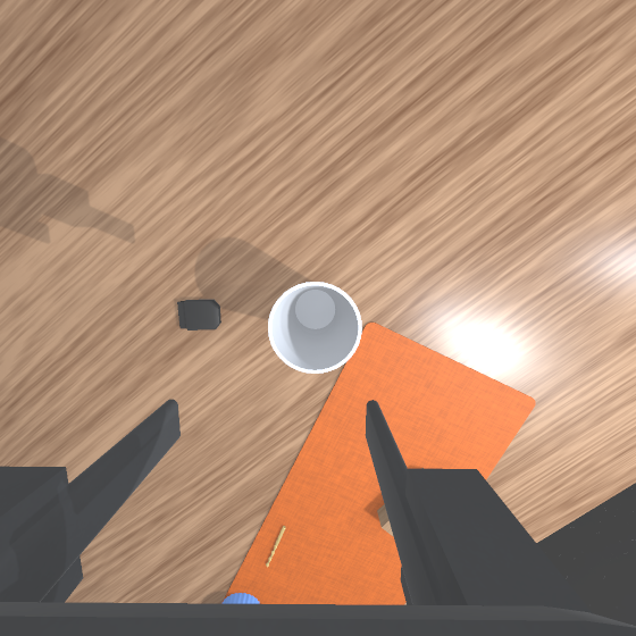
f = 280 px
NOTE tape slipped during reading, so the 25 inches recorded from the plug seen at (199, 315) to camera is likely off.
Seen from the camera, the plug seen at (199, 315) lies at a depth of 12.3 inches.
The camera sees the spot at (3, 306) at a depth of 12.6 inches.
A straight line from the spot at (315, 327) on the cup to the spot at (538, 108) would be 12.7 inches long.
